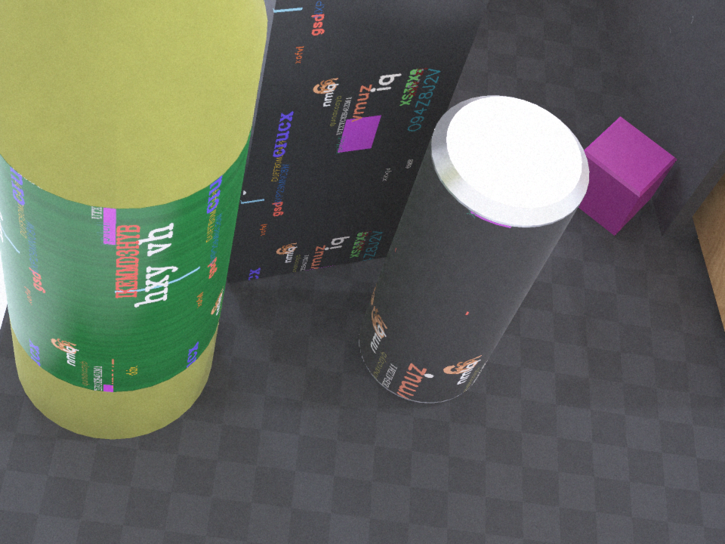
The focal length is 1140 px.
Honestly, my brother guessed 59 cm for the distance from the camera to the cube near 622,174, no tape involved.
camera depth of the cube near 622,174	50.7 cm.
